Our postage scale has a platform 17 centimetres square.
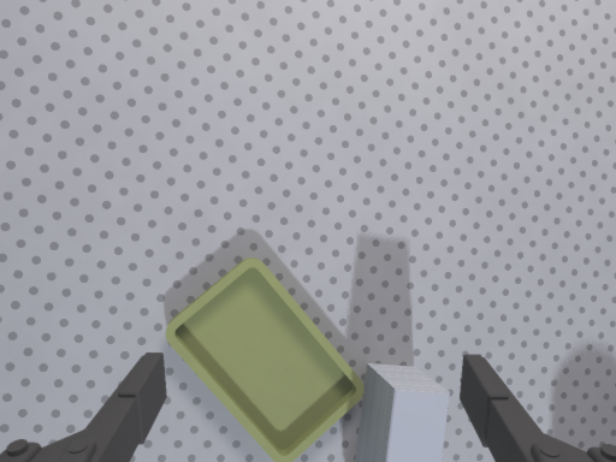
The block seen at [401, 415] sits 30.7 centimetres from the camera.
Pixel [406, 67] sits 36.6 centimetres from the camera.
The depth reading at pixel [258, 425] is 34.6 centimetres.
